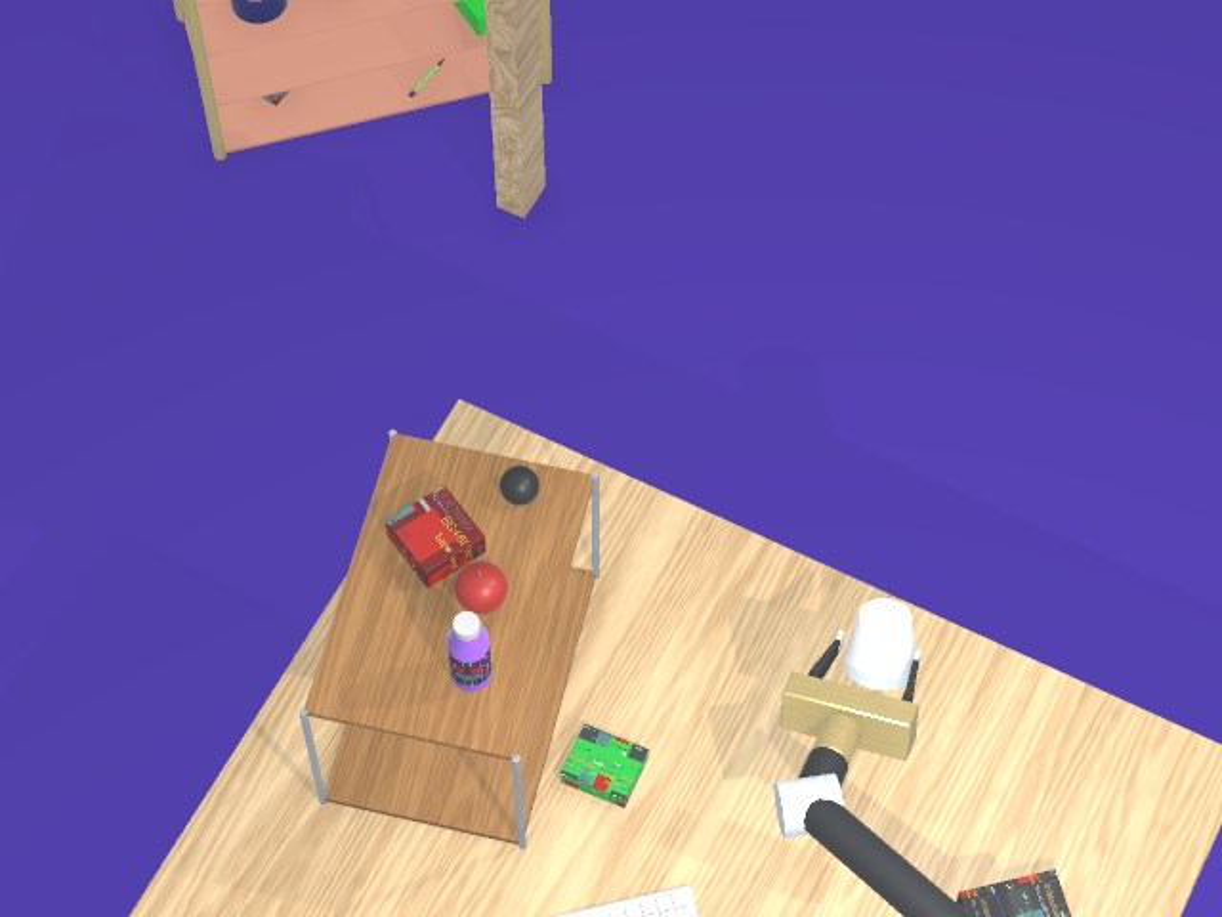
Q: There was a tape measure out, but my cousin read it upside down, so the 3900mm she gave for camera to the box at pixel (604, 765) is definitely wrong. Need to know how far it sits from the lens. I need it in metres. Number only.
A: 3.46
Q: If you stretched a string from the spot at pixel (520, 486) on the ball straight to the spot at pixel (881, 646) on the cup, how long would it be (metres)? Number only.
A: 0.46
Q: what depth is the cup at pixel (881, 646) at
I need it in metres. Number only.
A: 3.3
